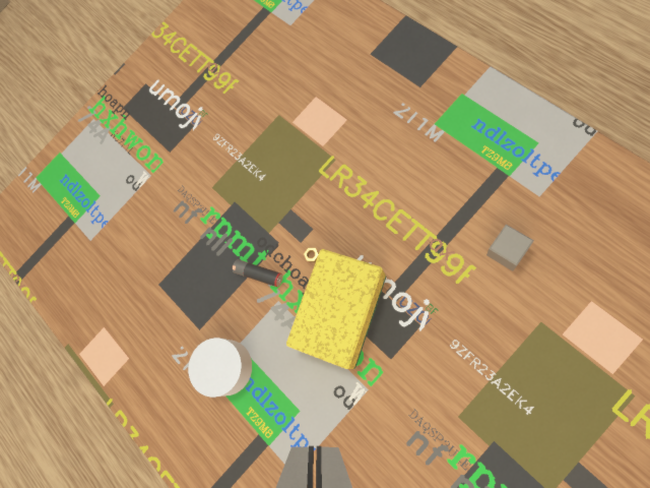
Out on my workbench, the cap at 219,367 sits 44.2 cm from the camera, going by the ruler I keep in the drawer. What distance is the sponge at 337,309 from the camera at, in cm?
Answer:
42.1 centimetres from the camera.
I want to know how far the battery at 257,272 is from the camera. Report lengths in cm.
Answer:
47.1 centimetres from the camera.
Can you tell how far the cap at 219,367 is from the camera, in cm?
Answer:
That's given as 44.2 centimetres.
